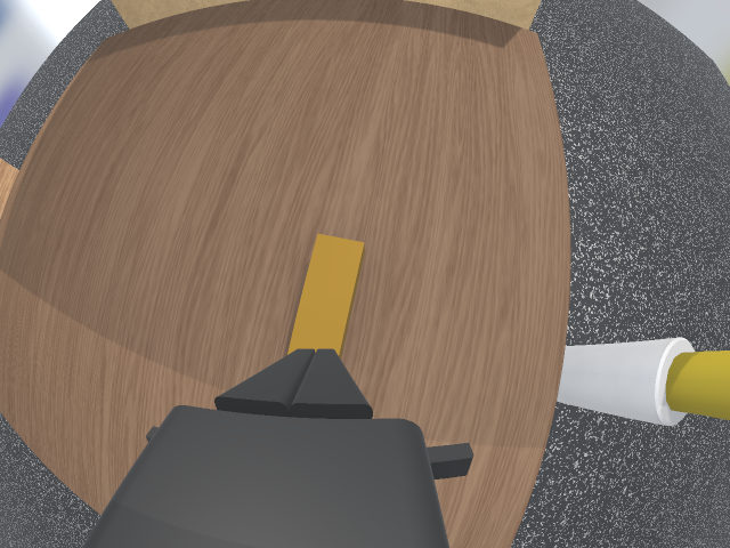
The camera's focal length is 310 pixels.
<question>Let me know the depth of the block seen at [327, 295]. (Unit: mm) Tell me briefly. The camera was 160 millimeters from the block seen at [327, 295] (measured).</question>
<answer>In camera coordinates, the block seen at [327, 295] has a depth of 160 millimeters.</answer>
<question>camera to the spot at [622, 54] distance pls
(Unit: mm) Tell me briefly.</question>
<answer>The camera is separated from the spot at [622, 54] by 992 millimeters.</answer>
